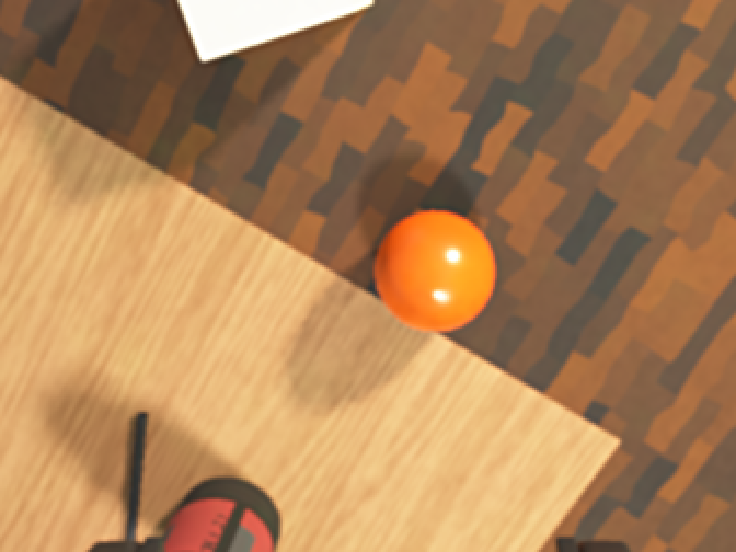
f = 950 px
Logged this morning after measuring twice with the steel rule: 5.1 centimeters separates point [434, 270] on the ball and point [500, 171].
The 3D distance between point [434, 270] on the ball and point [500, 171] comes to 5.1 centimeters.
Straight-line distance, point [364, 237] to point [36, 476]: 16.8 centimeters.
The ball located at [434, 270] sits 30.4 centimeters from the camera.
